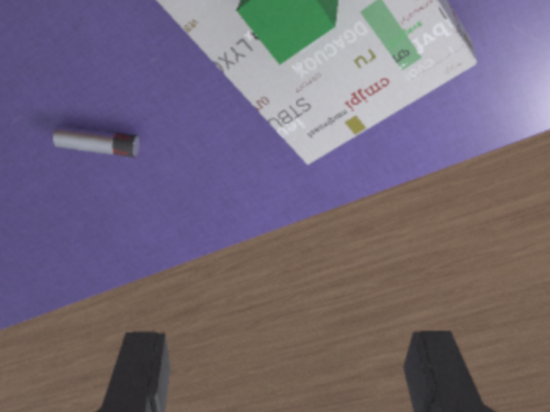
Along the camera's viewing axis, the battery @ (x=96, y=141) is 47 centimetres out.
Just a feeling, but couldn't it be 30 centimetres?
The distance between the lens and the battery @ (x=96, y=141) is 47 centimetres.
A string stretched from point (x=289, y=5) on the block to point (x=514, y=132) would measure 21 centimetres.
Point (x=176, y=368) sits 240 centimetres from the camera.
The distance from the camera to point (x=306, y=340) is 217 centimetres.
